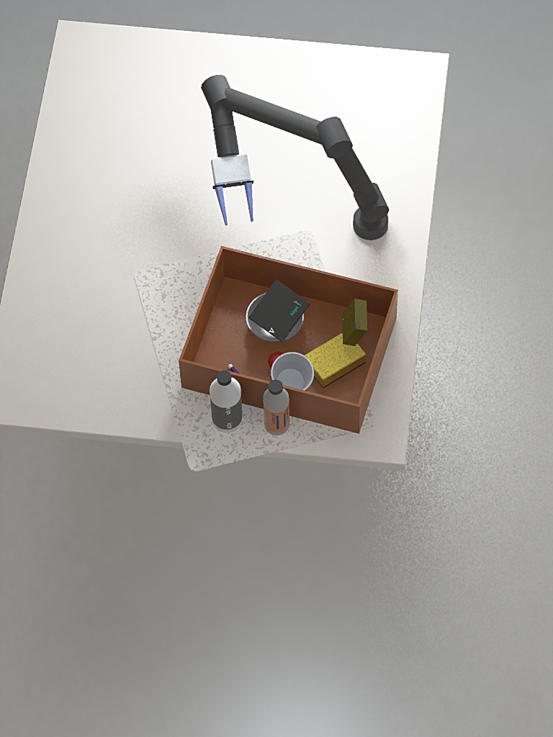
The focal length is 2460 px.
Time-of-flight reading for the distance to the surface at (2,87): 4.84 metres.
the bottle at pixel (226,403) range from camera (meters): 3.72
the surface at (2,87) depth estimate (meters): 4.84
